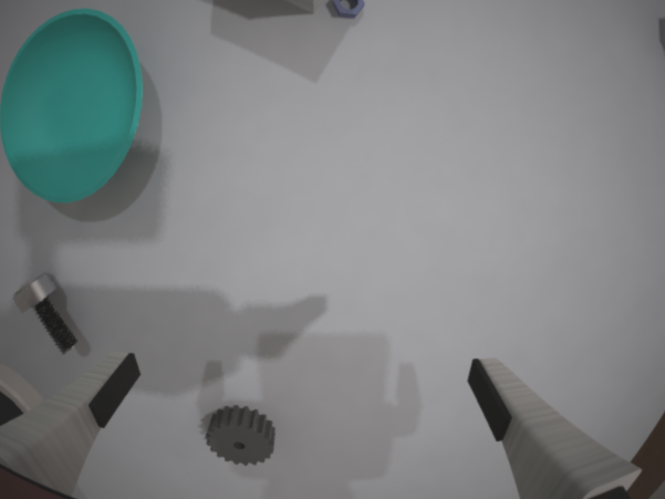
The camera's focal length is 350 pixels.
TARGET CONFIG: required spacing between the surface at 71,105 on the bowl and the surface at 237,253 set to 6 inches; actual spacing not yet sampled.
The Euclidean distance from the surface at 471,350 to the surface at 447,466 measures 5 inches.
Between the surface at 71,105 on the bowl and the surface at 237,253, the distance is 5 inches.
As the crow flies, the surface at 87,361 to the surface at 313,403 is 6 inches.
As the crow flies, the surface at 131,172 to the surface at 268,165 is 3 inches.
